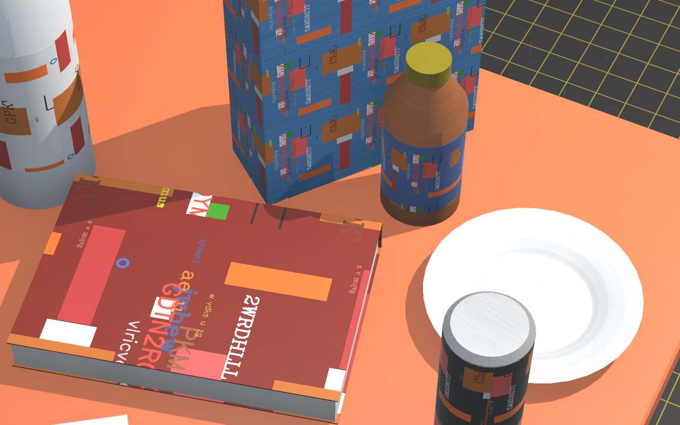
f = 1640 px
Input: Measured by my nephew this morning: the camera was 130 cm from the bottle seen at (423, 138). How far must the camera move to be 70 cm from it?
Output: 60 cm
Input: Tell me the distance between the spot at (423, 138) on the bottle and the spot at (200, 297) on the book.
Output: 21.7 cm
